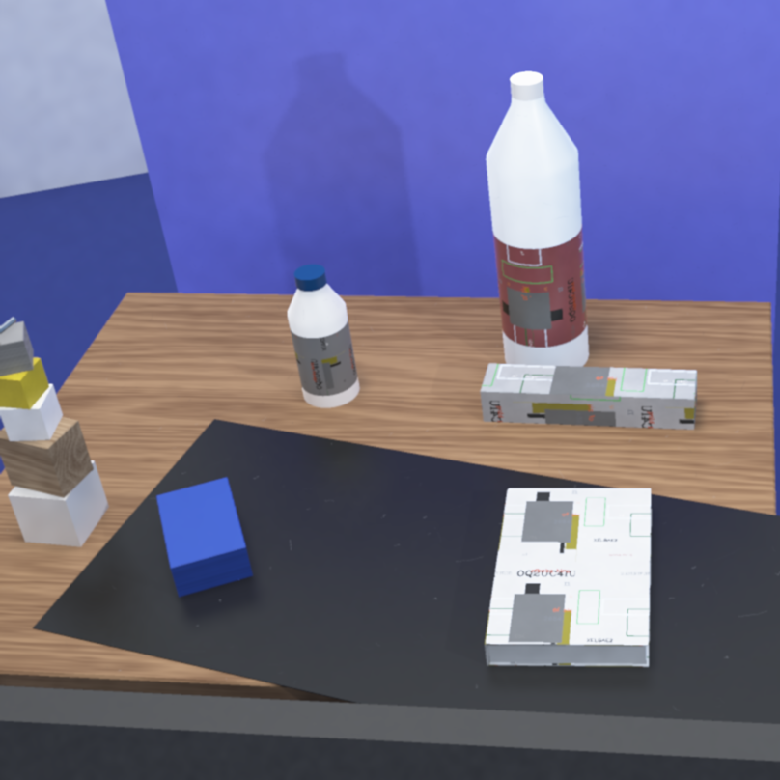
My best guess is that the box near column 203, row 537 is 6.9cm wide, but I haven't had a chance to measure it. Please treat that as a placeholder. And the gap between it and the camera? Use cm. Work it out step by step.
Real span: about 6.2 cm
Edges: (166, 546), (239, 527)
Span in the image = sqrt((239 - 166)^2 + (546 - 527)^2) = 75 px
Focal length: about 1370 px
Distance = focal length * real span / span in the image = 1370 * 6.2 / 75 = 113.3 cm
